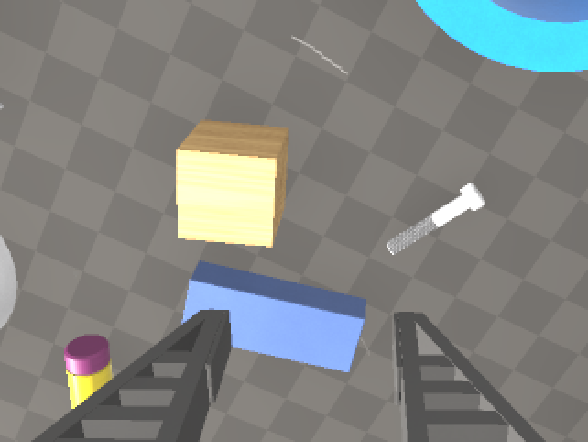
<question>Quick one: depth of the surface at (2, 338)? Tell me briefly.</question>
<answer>Looks like 11.9 inches.</answer>
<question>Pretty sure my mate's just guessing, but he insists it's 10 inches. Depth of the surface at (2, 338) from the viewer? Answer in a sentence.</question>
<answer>The depth is 11.9 inches.</answer>
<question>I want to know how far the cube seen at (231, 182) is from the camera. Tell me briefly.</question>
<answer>Around 8.7 inches.</answer>
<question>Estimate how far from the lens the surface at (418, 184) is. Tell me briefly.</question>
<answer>Maybe 9.8 inches.</answer>
